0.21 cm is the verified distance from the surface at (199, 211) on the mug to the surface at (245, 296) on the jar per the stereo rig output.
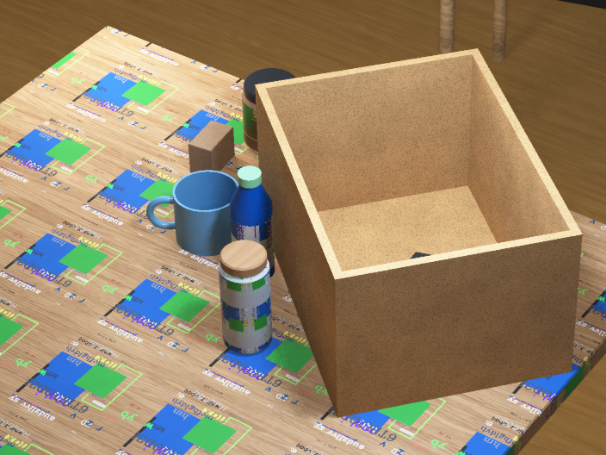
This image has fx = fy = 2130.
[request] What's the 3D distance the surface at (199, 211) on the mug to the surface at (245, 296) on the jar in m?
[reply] 0.21 cm can't be right. It looks like about 0.21 metres.
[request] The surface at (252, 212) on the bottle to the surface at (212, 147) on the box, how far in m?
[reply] Roughly 0.24 metres
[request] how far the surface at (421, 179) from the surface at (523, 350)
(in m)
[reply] Roughly 0.39 metres
